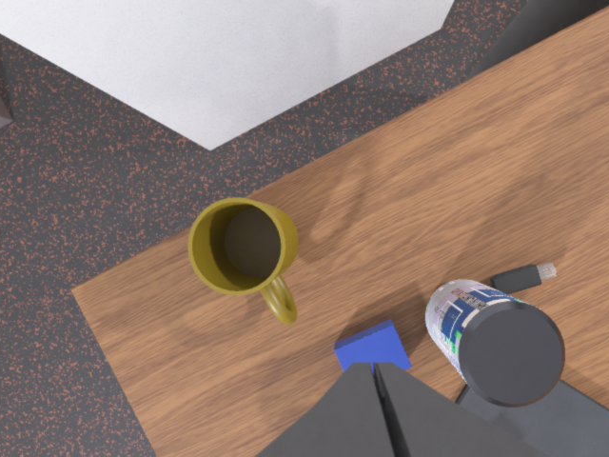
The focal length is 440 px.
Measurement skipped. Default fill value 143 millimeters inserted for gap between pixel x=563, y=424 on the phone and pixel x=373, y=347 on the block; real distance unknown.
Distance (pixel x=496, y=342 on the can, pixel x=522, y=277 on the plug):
126 millimeters
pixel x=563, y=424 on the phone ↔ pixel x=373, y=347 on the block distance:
180 millimeters
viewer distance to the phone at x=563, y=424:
366 millimeters
